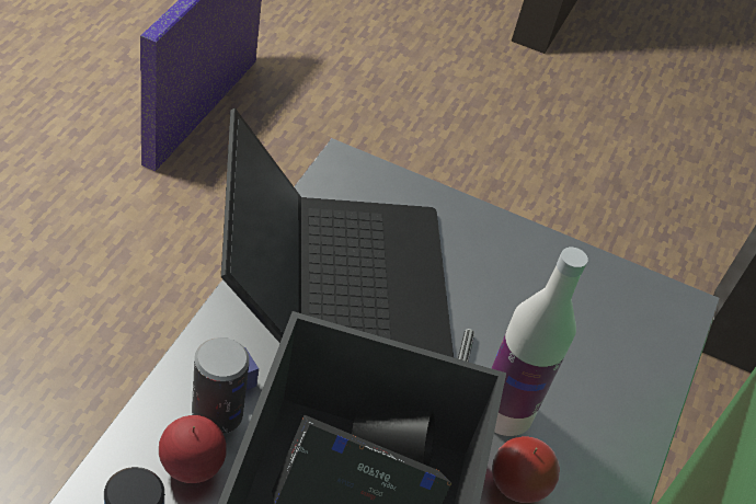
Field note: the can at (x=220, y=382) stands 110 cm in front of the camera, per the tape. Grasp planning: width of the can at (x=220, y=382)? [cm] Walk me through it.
Depth ≈ 110.0 cm (as stated)
Opposite edges: (192, 382), (246, 388)
Span in pixels = sqrt((246 - 192)^2 + (388 - 382)^2) = 54 px
Focal length ≈ 1080 px
Actual span = depth * span in pixels / focal length = 110.0 * 54 / 1080 = 5.5 cm
